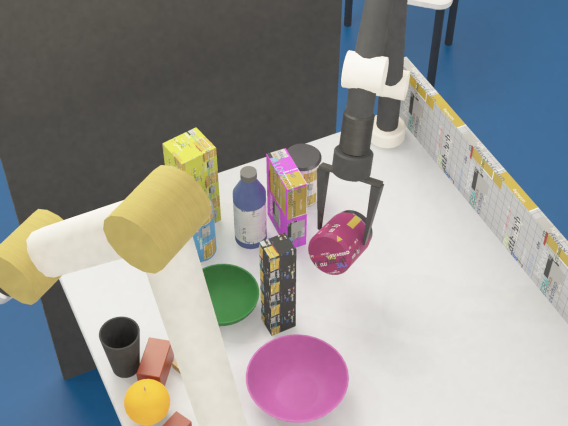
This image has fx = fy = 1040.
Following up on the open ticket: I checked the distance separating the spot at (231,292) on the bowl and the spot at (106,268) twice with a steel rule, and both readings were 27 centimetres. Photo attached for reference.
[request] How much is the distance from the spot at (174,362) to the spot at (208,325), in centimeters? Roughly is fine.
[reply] 65
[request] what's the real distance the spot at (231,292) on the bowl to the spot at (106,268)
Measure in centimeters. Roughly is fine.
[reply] 27
